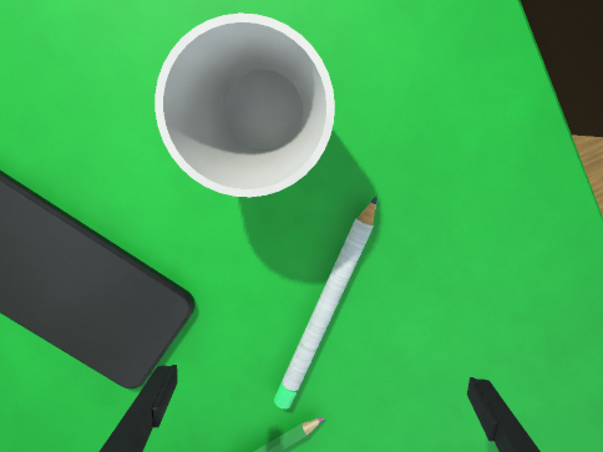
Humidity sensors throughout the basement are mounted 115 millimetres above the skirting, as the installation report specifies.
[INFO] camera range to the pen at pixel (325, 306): 271 millimetres
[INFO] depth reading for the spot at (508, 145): 260 millimetres
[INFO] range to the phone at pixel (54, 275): 272 millimetres
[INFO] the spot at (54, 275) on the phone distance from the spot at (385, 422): 209 millimetres
